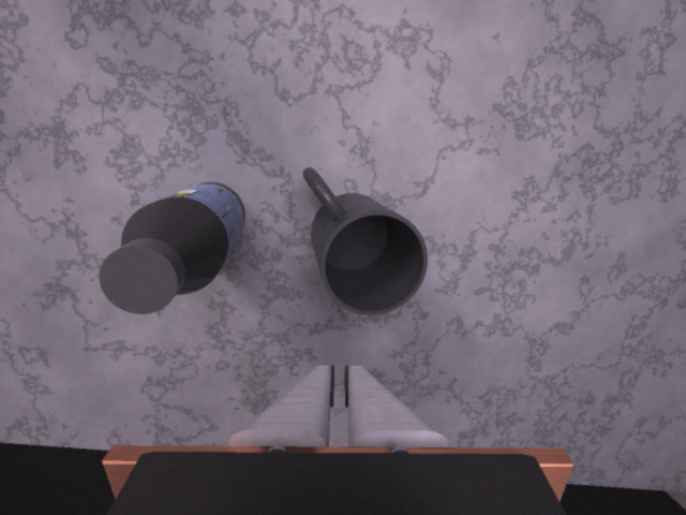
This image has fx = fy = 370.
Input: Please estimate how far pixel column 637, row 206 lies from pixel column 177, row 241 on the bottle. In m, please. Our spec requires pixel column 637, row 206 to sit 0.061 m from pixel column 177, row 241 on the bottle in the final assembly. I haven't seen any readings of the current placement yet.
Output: 0.422 m
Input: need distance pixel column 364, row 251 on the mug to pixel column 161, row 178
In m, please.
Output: 0.18 m
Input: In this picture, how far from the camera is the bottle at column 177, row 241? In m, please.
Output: 0.172 m
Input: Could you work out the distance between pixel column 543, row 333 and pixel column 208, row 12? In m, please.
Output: 0.425 m
